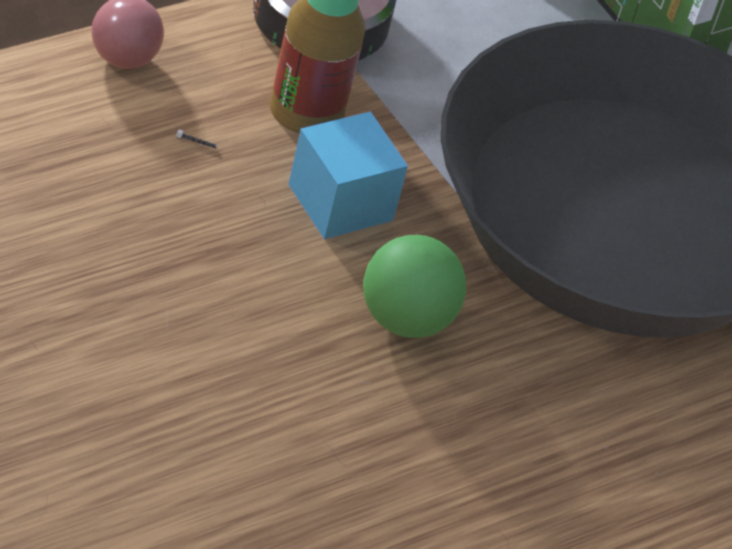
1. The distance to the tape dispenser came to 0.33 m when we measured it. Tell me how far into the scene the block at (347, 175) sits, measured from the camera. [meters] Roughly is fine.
1.5 m
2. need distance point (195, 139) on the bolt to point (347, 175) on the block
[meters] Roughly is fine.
0.1 m
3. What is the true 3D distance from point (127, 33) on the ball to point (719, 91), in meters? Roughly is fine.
0.4 m
